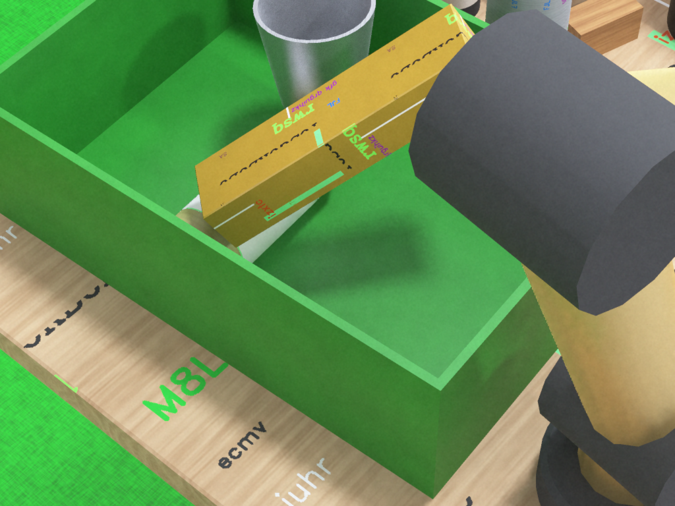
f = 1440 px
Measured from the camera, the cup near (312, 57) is 94.6 cm away.
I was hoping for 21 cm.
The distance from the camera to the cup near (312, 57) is 94.6 cm.
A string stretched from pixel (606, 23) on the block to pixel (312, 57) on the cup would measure 27.1 cm.
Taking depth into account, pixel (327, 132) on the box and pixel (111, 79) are 24.3 cm apart.
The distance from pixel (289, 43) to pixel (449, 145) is 42.5 cm.
